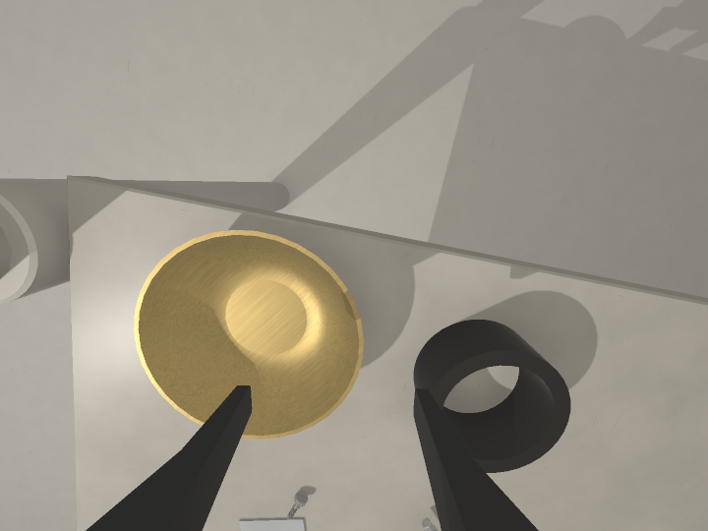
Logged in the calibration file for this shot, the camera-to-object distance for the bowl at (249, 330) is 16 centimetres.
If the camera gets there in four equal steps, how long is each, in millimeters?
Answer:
40 millimeters.
